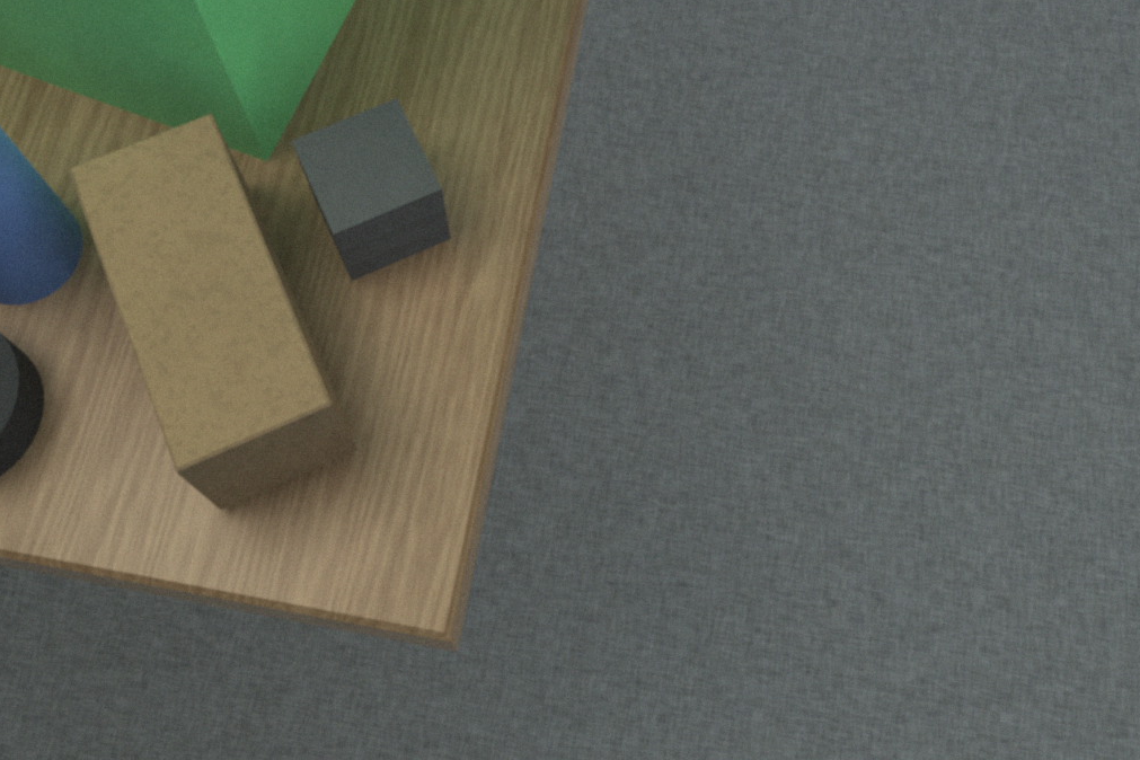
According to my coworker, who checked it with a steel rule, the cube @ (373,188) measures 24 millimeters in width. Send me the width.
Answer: 24 millimeters.
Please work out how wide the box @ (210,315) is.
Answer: 31 millimeters.
